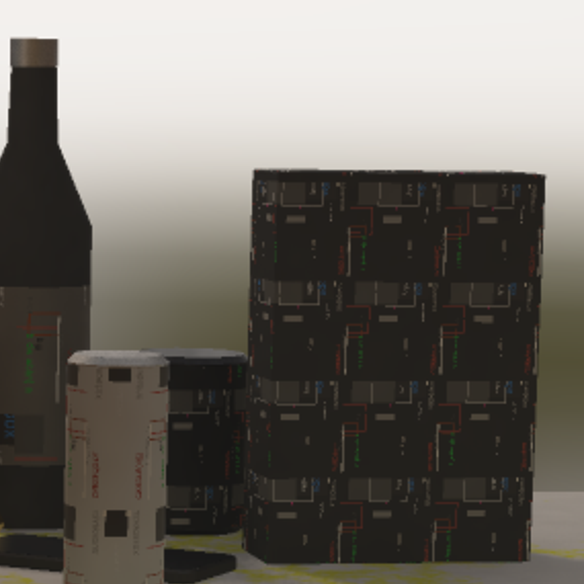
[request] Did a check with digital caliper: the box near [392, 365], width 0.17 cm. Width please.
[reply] That 0.17 cm doesn't fit this picture. I'd estimate 0.17 m.
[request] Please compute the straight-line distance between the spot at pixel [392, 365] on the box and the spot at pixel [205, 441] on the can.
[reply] 0.15 m
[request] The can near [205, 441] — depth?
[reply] 1.82 m
